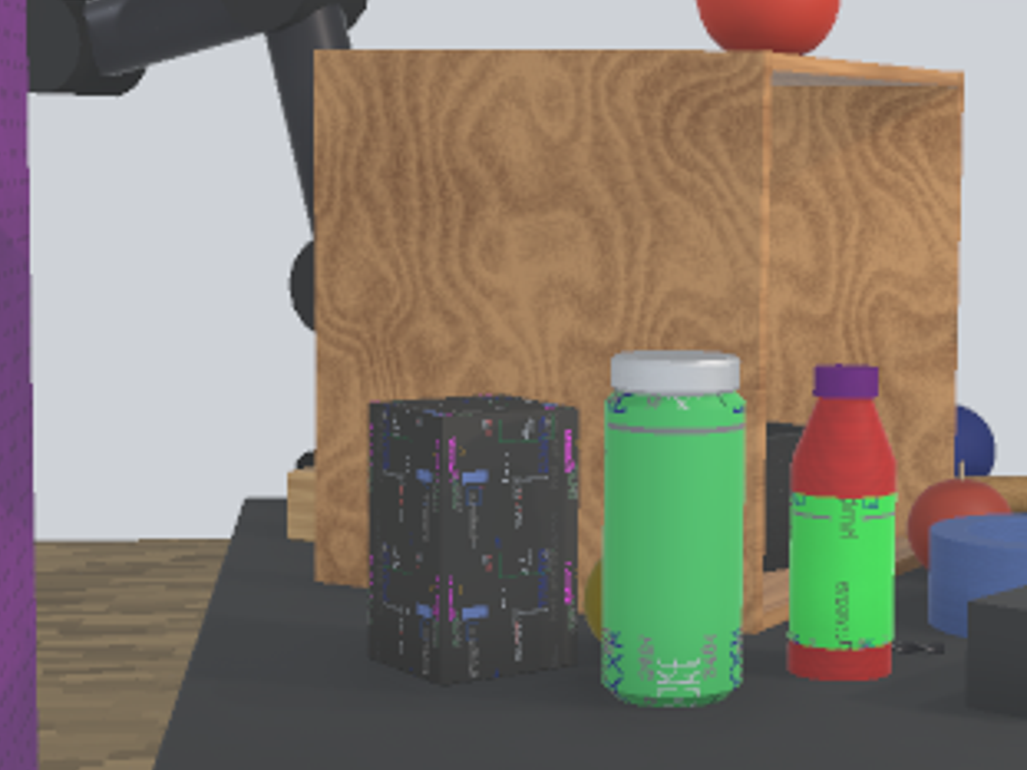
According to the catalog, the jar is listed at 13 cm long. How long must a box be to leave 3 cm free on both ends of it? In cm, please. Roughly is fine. 19 cm
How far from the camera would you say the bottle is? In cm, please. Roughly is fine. roughly 88 cm
